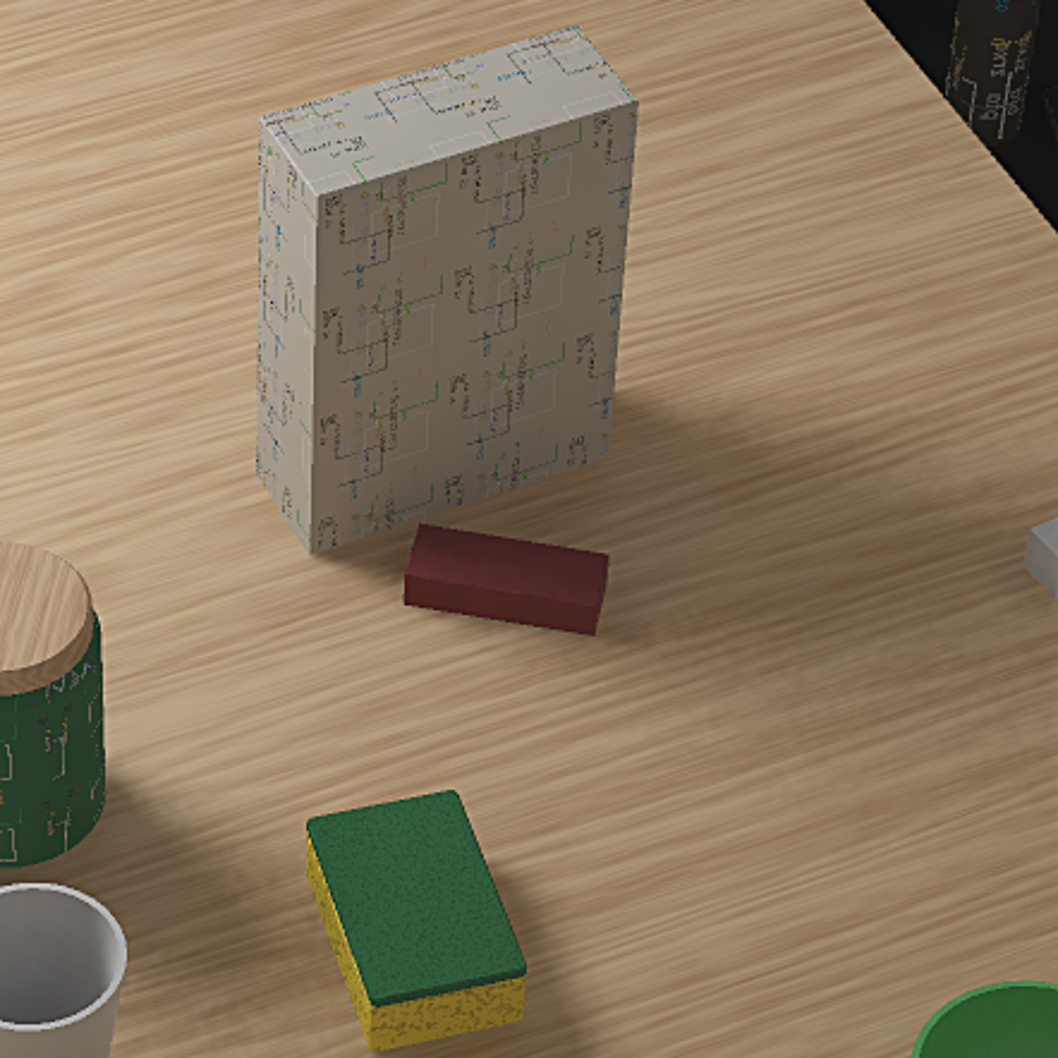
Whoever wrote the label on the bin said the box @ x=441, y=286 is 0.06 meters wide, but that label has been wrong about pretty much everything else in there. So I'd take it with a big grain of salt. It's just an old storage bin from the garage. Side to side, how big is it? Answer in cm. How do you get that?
Depth ≈ 206.2 cm
Opposite edges: (260, 287), (621, 291)
Apparent span = √((621 − 260)² + (291 − 287)²) = 361 px
Focal length ≈ 4490 px
True span = depth × apparent span / focal length = 206.2 × 361 / 4490 = 16.6 cm
